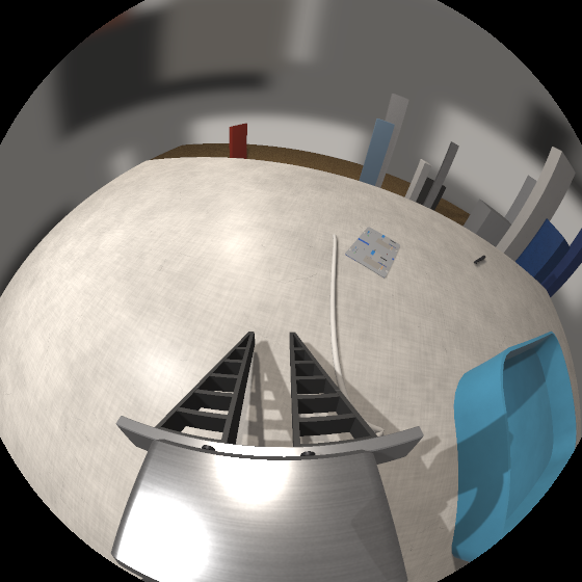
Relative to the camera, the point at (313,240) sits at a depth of 233 mm.
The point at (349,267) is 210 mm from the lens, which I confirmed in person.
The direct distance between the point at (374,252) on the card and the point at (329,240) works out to 58 mm.
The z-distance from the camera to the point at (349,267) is 210 mm.
